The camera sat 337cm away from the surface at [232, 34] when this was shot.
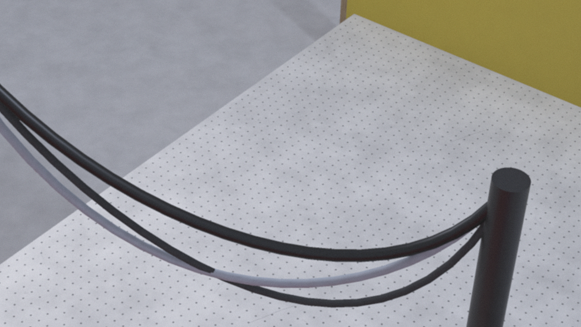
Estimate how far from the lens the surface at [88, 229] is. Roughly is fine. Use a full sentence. The z-distance from the camera to the surface at [88, 229] is 150cm.
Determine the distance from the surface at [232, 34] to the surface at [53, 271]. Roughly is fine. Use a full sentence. A straight line from the surface at [232, 34] to the surface at [53, 271] would be 199cm long.
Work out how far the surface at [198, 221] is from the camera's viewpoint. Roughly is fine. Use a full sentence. The distance from the camera to the surface at [198, 221] is 99cm.
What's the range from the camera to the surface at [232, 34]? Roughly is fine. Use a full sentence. The depth of the surface at [232, 34] is 337cm.
